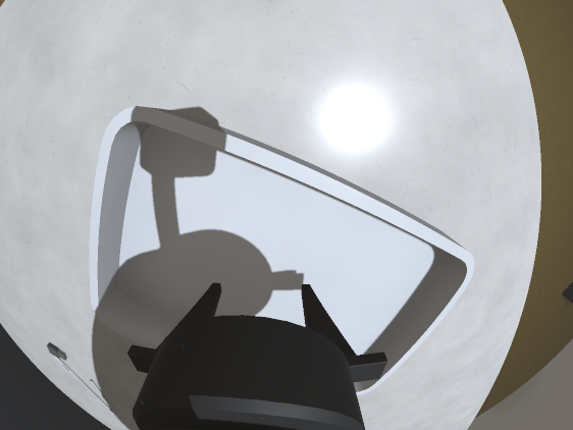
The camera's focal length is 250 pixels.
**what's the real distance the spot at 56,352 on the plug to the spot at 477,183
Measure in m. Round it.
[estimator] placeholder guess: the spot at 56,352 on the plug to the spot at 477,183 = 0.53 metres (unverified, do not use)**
0.49 metres

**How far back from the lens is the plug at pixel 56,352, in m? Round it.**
0.19 metres

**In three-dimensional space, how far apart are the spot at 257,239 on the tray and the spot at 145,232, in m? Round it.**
0.08 metres

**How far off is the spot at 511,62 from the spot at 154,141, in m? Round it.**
0.27 metres

